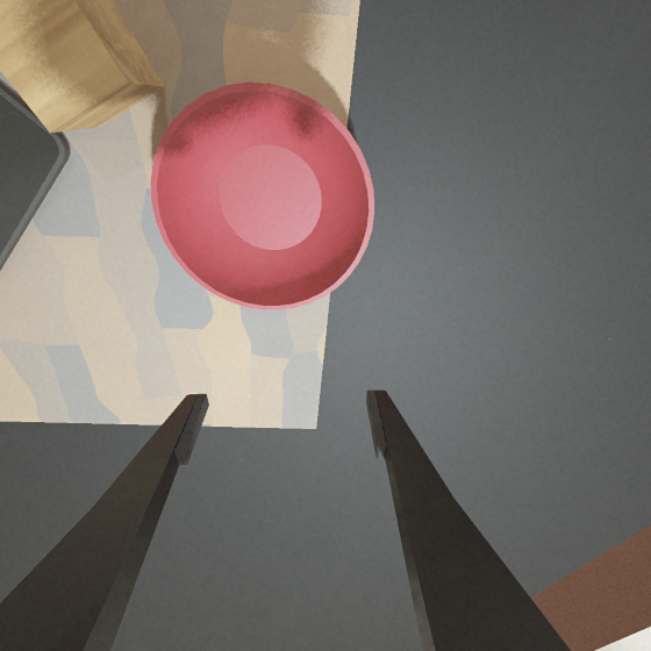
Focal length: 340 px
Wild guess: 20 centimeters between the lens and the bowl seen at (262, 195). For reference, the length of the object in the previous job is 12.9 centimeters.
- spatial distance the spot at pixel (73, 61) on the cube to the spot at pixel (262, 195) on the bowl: 9.6 centimeters.
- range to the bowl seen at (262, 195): 20.4 centimeters.
